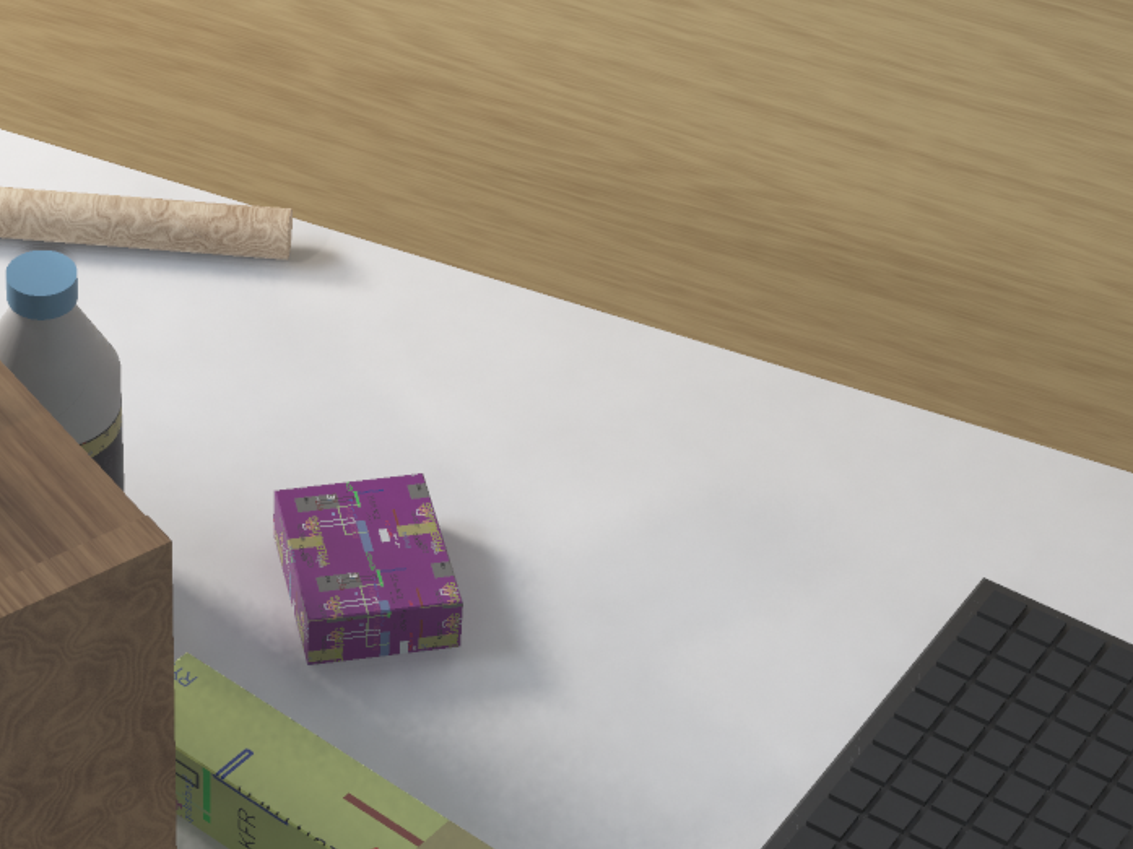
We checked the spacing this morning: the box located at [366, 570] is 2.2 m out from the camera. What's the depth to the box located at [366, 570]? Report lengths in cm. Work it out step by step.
Depth ~ 220.0 cm, as given
There's nothing to calculate: the depth is 220.0 cm.
